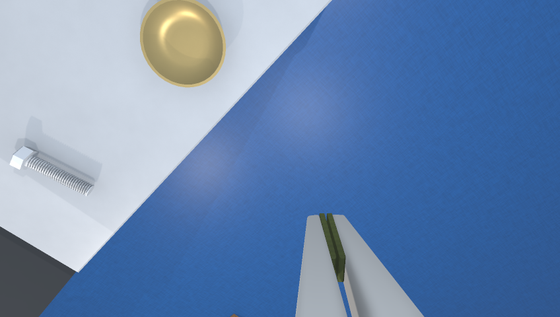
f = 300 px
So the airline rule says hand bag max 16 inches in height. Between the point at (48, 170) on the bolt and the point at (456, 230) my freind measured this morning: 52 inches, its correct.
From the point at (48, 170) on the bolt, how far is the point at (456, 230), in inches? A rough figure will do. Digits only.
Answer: 52
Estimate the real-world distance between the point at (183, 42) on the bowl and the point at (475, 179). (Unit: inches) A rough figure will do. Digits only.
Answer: 47
